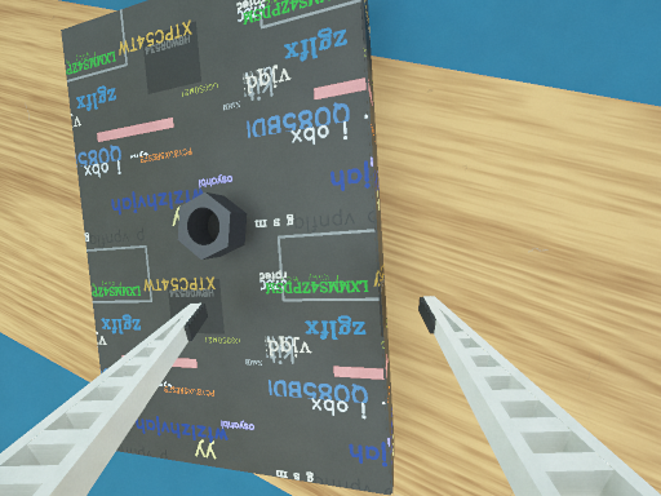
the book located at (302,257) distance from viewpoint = 12.5 centimeters
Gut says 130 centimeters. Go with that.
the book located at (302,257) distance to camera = 12.5 centimeters
